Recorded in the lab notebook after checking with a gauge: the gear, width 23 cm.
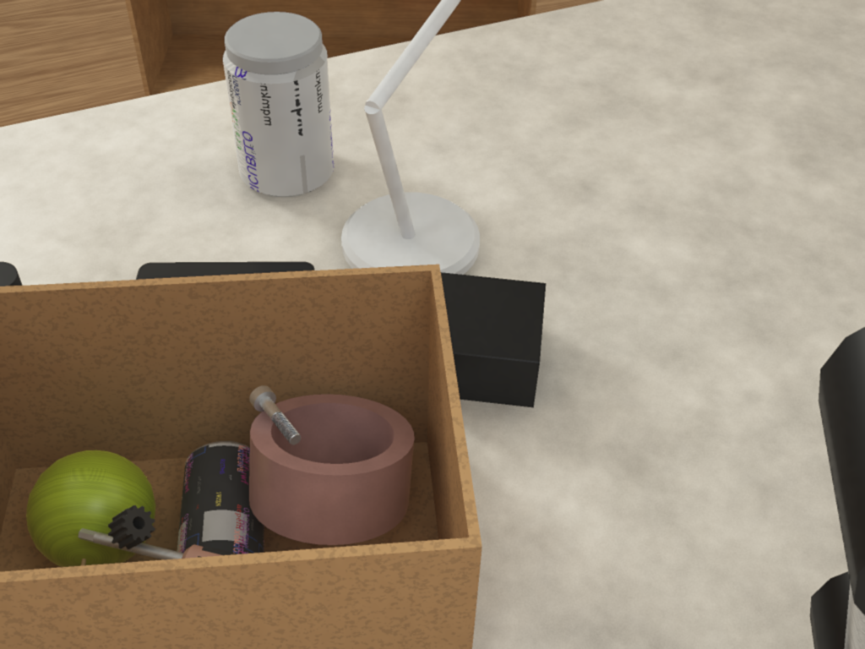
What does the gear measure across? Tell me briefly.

It looks closer to 23 mm, so I'd double-check that 23 cm.

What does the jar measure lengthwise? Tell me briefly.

Approximately 161 mm.

